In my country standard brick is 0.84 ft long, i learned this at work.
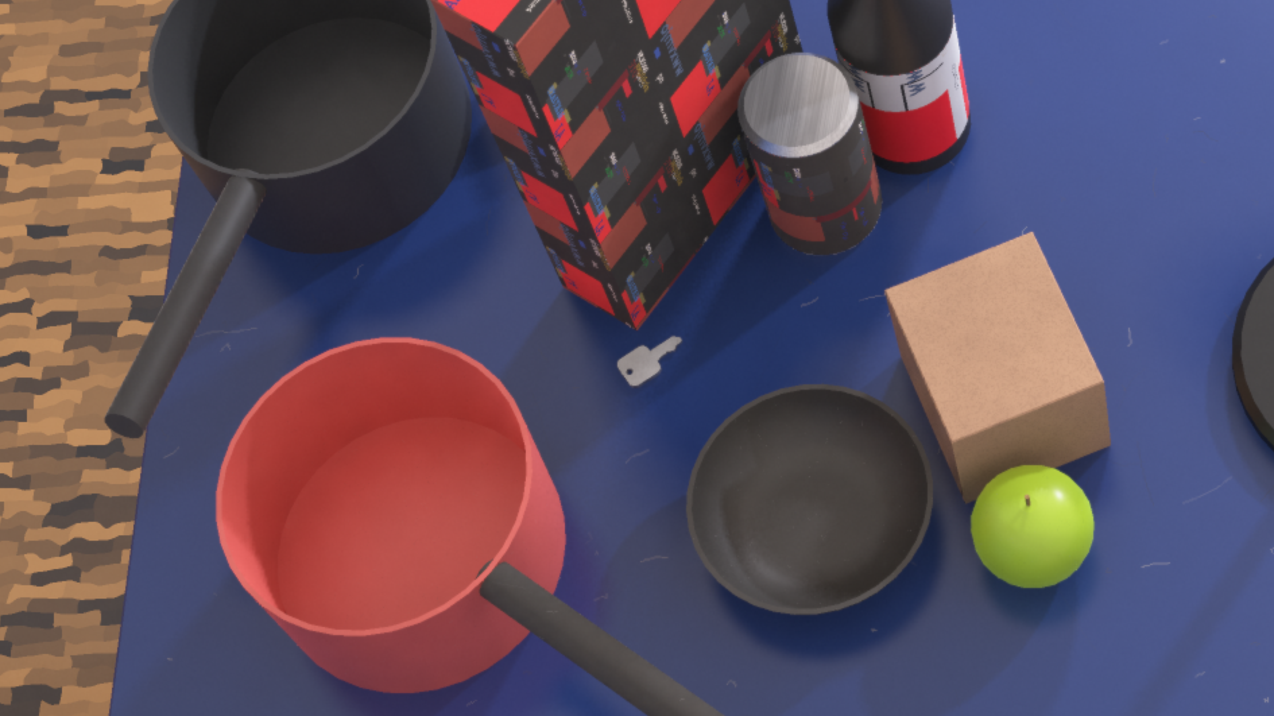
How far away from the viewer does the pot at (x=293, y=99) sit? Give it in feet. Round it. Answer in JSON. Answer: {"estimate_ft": 6}
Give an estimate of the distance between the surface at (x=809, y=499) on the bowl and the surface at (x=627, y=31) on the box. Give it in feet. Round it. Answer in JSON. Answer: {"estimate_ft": 1}
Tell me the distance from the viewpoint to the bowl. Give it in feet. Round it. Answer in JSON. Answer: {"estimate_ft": 5}
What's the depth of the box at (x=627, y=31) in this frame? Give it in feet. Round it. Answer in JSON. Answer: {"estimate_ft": 5}
